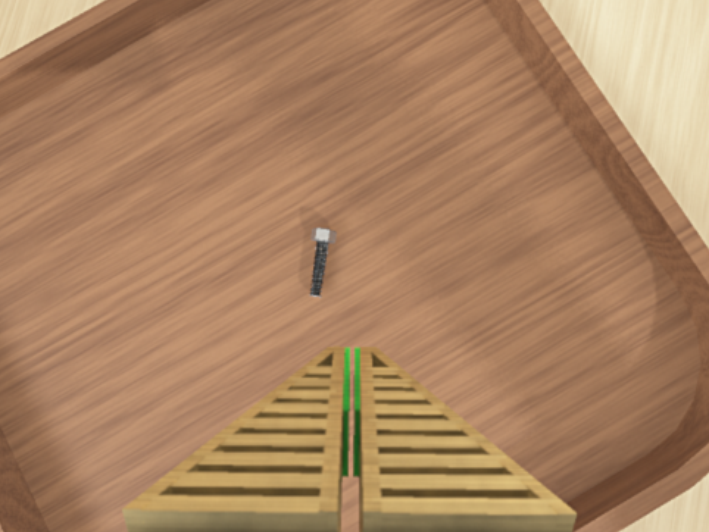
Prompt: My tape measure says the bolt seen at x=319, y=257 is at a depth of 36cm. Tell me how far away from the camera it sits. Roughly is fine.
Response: 36cm

